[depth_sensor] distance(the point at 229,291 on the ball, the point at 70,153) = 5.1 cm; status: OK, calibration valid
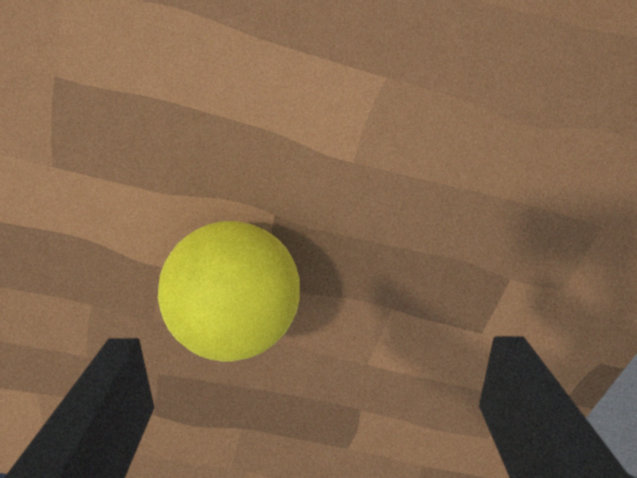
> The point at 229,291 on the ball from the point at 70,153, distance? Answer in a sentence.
That's given as 5.1 cm.
